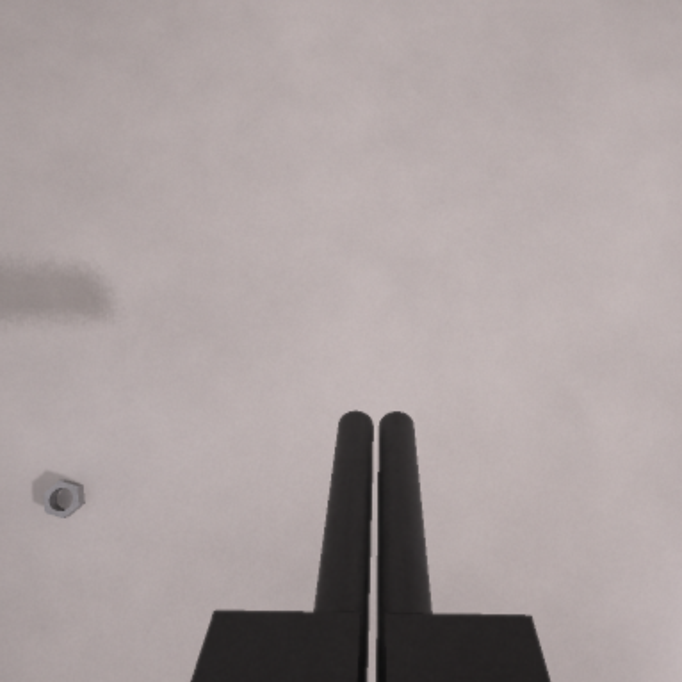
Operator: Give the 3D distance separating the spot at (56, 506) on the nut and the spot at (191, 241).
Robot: about 0.092 m
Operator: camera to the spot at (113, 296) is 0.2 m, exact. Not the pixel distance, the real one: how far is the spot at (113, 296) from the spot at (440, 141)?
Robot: about 0.128 m
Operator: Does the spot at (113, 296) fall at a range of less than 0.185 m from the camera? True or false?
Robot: false
